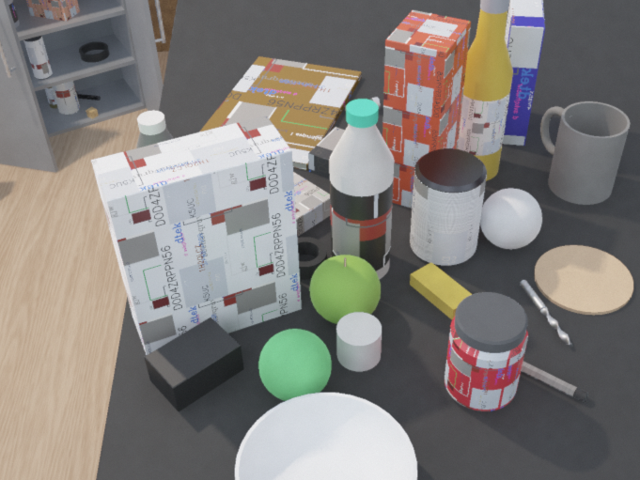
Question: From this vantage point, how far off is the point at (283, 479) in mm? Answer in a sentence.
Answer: The camera is separated from the point at (283, 479) by 685 mm.

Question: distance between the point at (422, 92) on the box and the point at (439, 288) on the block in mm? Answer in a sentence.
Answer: The point at (422, 92) on the box and the point at (439, 288) on the block are 207 mm apart.

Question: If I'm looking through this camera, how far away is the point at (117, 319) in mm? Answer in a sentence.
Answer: The z-distance from the camera to the point at (117, 319) is 1957 mm.

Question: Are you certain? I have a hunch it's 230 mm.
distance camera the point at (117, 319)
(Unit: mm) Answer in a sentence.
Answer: Measured from the camera, the point at (117, 319) is 1957 mm away.

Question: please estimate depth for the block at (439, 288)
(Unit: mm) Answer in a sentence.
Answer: The z-distance from the camera to the block at (439, 288) is 835 mm.

